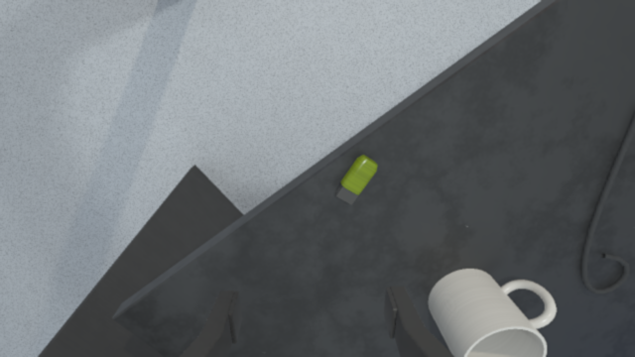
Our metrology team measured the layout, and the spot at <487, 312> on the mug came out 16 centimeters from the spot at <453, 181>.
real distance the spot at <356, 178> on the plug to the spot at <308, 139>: 90.4 centimeters
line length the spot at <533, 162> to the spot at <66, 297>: 180.3 centimeters
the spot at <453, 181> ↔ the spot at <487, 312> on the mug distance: 16 centimeters
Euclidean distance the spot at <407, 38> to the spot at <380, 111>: 26.5 centimeters
